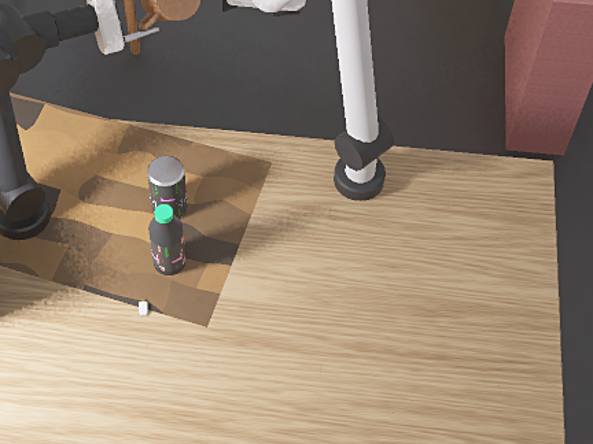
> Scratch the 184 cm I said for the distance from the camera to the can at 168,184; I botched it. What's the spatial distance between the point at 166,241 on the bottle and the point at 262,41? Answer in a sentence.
The distance from the point at 166,241 on the bottle to the point at 262,41 is 141 cm.
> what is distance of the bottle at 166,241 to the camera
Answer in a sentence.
The bottle at 166,241 sits 187 cm from the camera.
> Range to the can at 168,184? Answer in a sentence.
The z-distance from the camera to the can at 168,184 is 193 cm.
